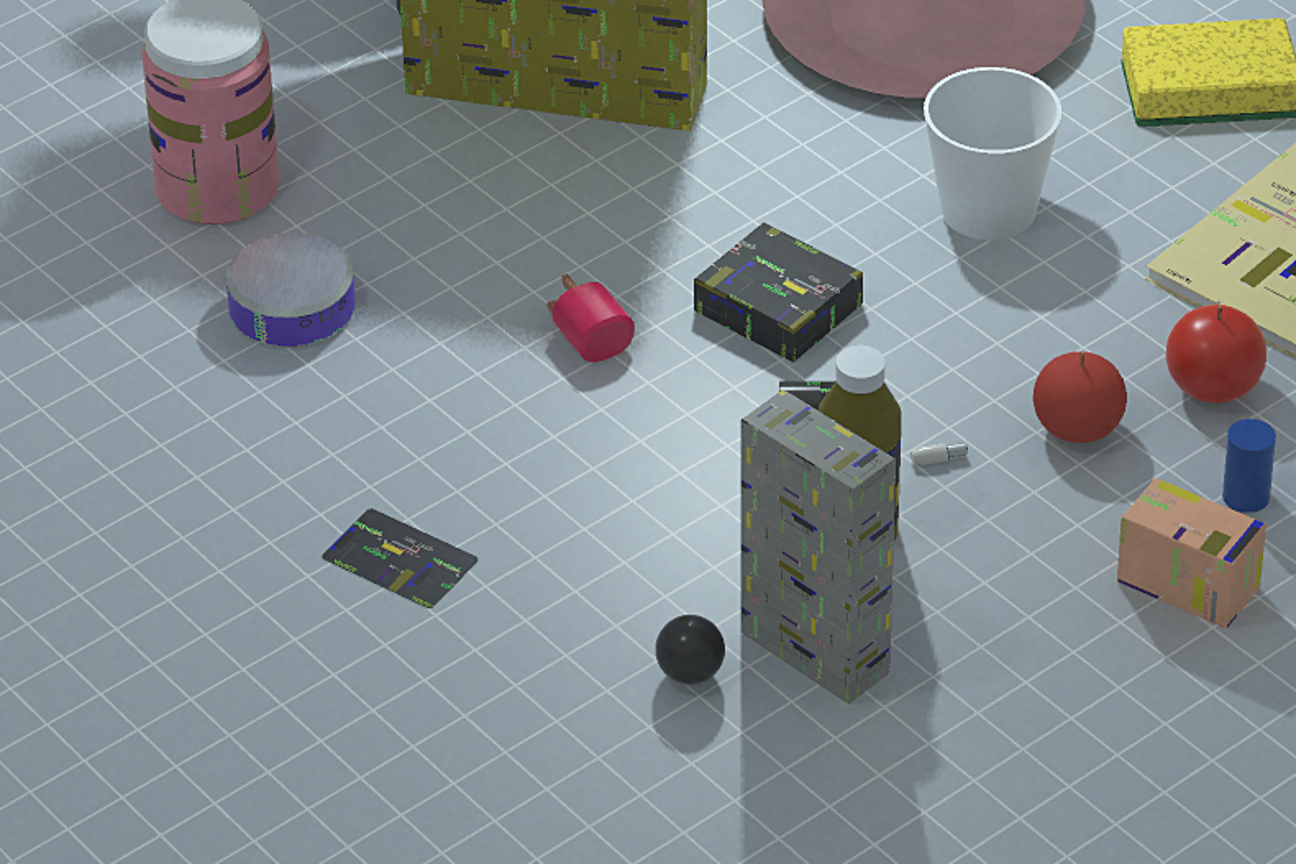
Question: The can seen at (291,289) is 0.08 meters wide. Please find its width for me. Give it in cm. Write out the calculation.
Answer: Physical size = 8.0 cm (as stated)
So the width is 8.0 cm.
